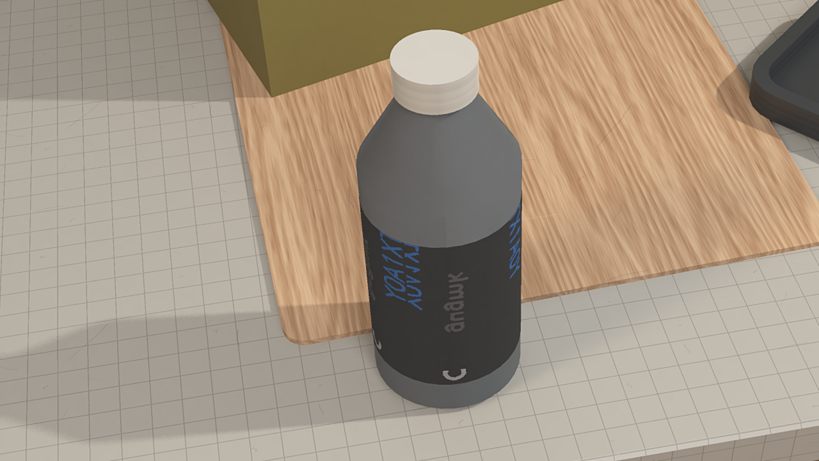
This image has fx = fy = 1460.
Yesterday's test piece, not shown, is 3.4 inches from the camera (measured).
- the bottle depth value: 20 inches.
